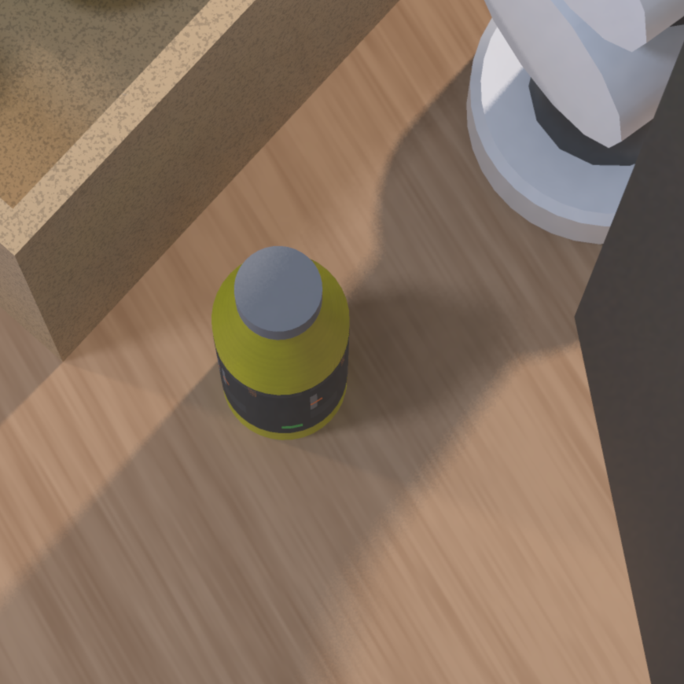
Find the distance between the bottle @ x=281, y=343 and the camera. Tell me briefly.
Depth: 36.8 inches.

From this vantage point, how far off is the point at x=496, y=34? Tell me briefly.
The depth is 41.7 inches.

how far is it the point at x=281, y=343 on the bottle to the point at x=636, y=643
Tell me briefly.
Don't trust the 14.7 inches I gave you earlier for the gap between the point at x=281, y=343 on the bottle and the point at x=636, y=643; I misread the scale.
Around 8.2 inches.

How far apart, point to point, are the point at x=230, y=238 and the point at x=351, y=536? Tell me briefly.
Close to 5.1 inches.

